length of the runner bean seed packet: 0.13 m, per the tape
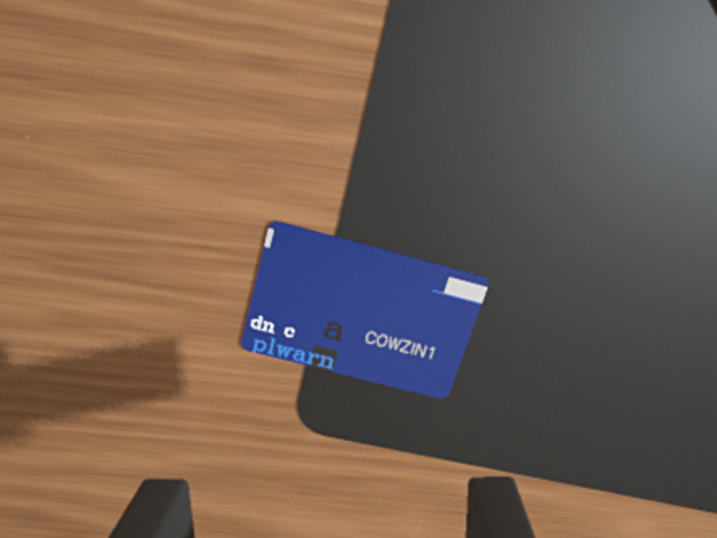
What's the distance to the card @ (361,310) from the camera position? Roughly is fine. approx. 0.22 m
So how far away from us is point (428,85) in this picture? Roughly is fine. approx. 0.2 m
